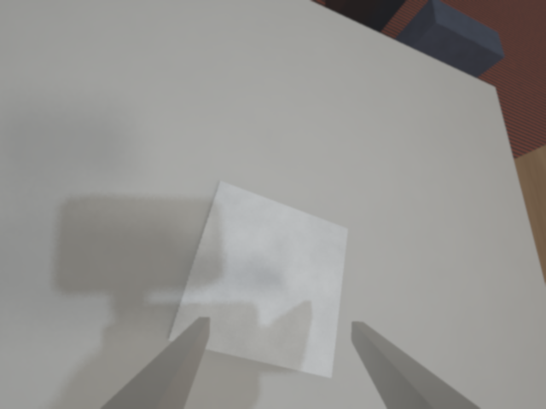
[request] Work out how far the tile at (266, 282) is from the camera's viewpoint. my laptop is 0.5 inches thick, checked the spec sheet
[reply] Approx. 8.5 inches.
